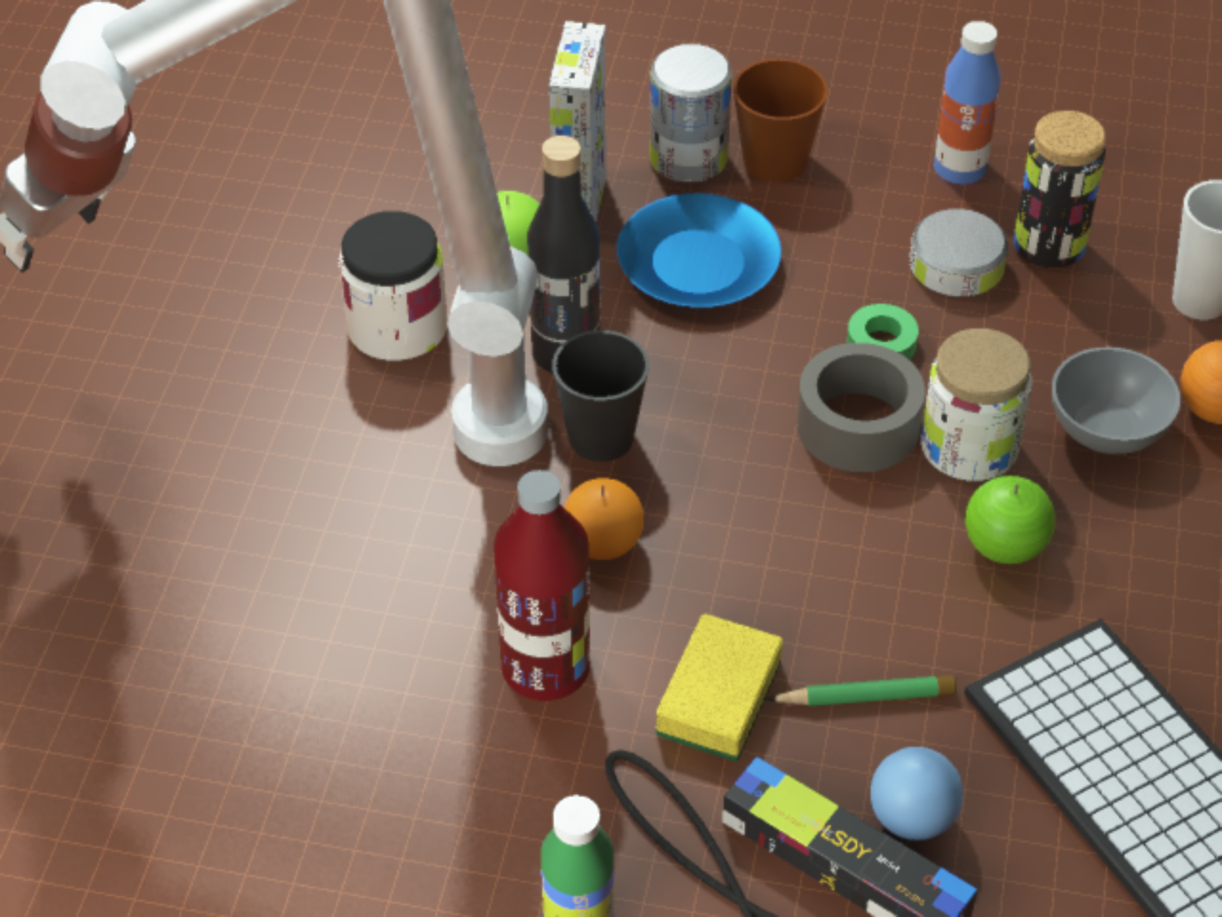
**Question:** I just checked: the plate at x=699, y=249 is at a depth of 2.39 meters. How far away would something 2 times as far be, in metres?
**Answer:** 4.78 meters

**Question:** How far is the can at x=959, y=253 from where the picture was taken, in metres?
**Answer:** 2.33 meters

